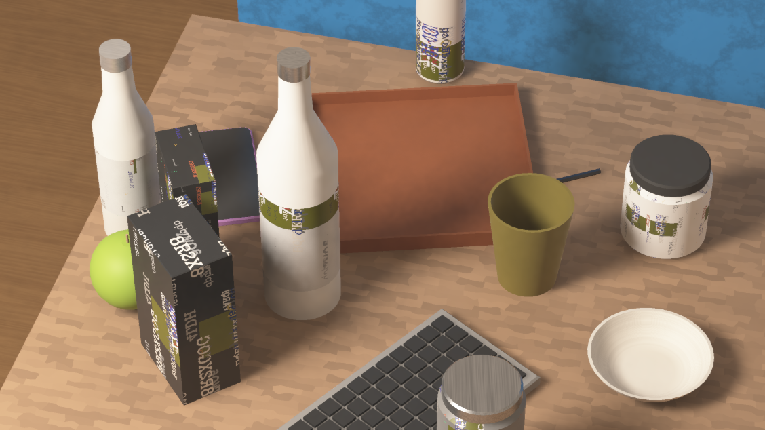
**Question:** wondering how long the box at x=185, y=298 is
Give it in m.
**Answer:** About 0.2 m.

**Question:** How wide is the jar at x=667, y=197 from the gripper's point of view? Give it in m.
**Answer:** 0.09 m wide.

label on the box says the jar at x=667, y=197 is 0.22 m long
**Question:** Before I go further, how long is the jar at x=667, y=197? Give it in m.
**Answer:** It's 0.22 m long.

